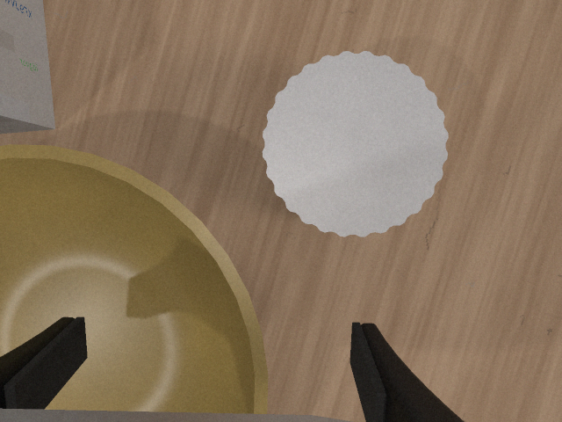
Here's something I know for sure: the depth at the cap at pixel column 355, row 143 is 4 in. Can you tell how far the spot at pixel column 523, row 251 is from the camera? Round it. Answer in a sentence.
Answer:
The camera is 5 in from the spot at pixel column 523, row 251.
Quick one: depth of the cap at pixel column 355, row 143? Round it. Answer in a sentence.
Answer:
The camera is 4 in from the cap at pixel column 355, row 143.
